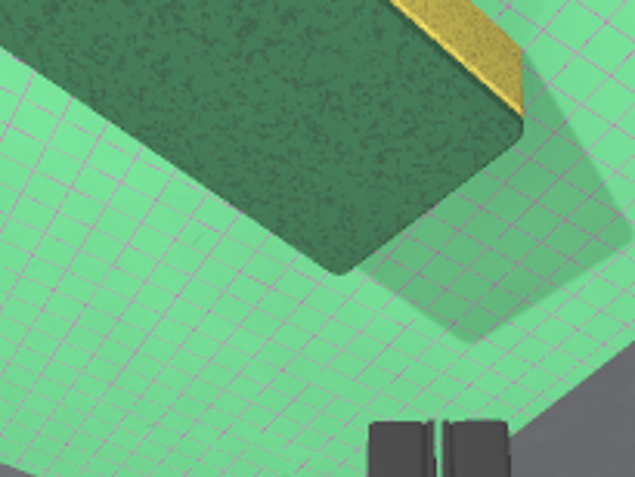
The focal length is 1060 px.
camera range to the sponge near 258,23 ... 0.241 m.
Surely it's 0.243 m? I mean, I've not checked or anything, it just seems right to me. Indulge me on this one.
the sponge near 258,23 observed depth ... 0.241 m.
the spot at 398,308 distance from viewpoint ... 0.349 m.
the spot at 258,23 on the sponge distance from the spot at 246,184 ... 0.046 m.
